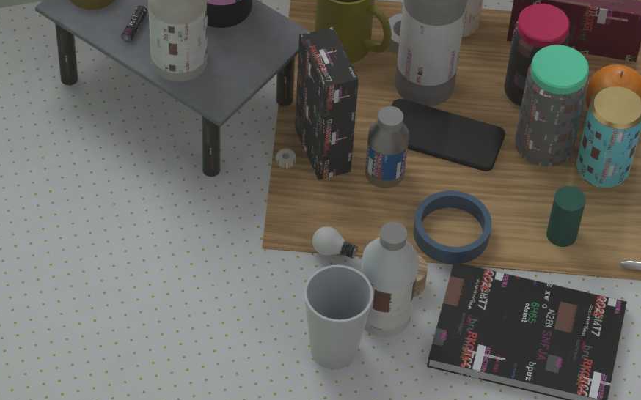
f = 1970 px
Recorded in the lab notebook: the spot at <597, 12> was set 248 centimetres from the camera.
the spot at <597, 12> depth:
248 centimetres
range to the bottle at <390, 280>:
218 centimetres
